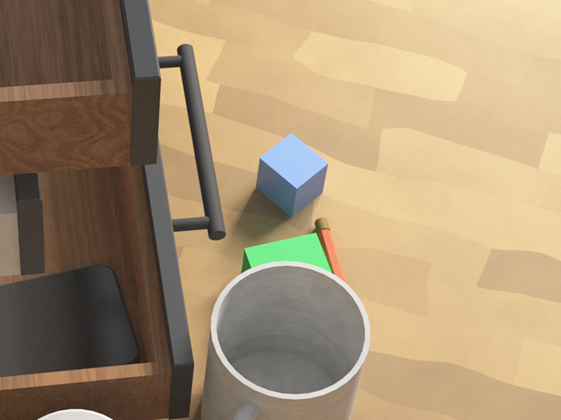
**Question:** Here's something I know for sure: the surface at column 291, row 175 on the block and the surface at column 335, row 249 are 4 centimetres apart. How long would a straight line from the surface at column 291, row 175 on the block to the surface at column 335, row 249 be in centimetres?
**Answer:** 4

